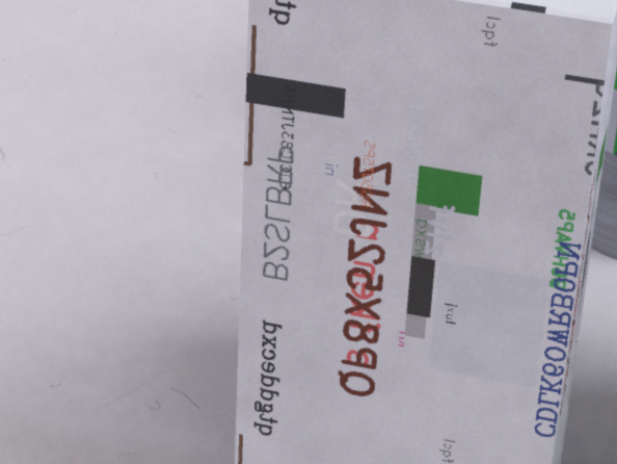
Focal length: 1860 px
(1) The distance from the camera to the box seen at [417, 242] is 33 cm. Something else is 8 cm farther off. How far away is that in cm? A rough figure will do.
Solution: 41 cm
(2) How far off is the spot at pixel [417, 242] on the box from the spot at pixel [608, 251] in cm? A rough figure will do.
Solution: About 16 cm
